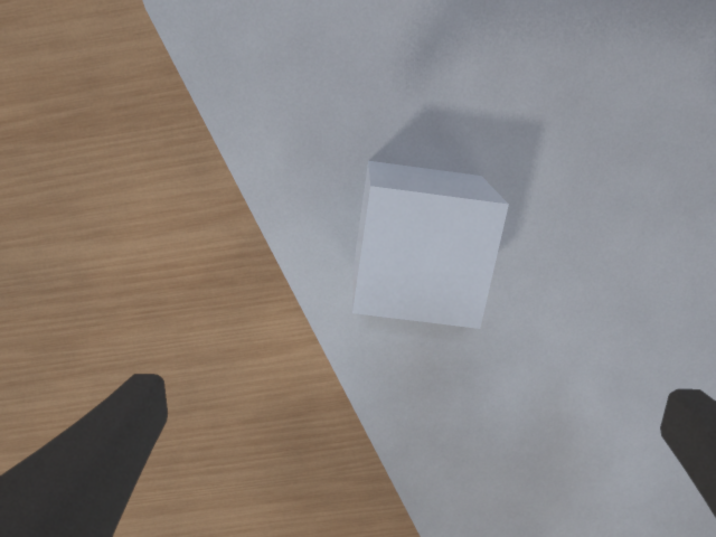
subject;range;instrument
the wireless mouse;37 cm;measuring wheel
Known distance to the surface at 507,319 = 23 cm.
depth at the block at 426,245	18 cm
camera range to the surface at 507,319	23 cm
